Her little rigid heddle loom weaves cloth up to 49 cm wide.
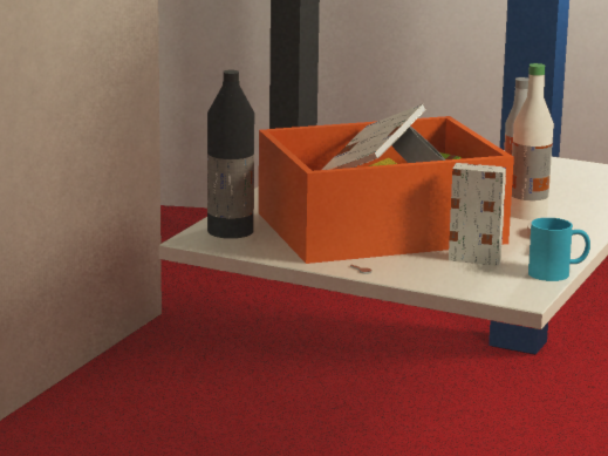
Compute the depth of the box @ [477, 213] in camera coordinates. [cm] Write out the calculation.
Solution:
Actual size ≈ 9.2 cm
Edge pixels: (451, 212), (503, 215)
Apparent size = sqrt((503 - 451)^2 + (215 - 212)^2) = 52 px
Focal length ≈ 1660 px
Depth = focal length * actual size / apparent size = 1660 * 9.2 / 52 = 293.7 cm
